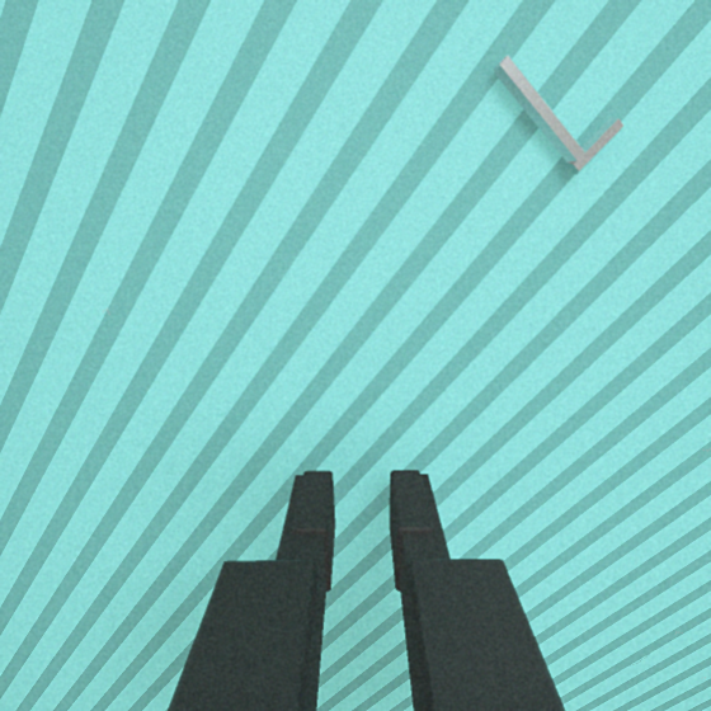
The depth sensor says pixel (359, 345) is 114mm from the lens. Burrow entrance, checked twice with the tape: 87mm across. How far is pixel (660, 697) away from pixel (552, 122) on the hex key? around 277mm
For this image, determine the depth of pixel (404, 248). around 103mm
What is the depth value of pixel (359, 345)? 114mm
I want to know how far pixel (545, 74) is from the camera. around 88mm
